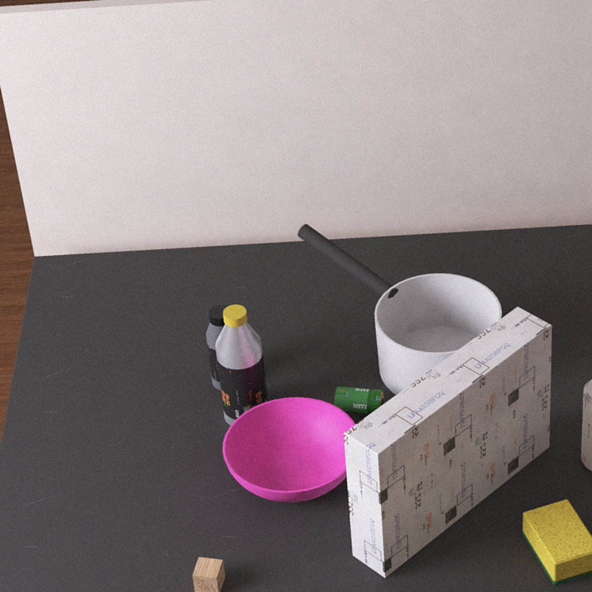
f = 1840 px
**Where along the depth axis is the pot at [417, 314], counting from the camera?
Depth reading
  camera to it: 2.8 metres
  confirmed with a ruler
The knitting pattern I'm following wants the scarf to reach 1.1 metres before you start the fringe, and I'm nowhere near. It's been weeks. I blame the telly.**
2.8 metres

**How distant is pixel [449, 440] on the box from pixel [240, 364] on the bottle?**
around 0.36 metres

